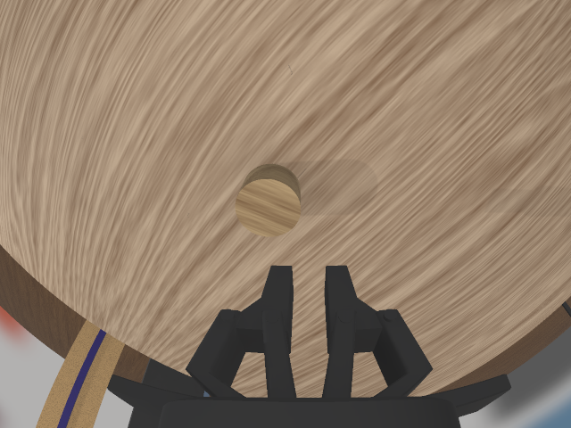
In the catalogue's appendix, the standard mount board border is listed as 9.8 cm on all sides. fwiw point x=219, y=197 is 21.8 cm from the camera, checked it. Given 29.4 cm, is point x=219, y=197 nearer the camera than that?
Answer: Yes.
